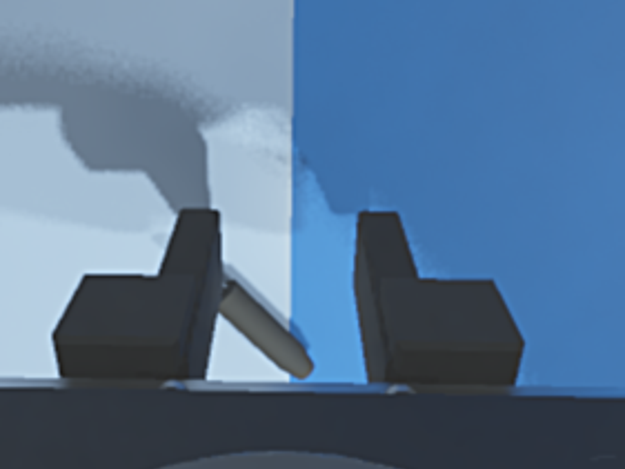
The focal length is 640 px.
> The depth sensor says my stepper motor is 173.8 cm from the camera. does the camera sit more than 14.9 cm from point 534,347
Yes
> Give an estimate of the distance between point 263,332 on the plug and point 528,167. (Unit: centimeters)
8.2 cm
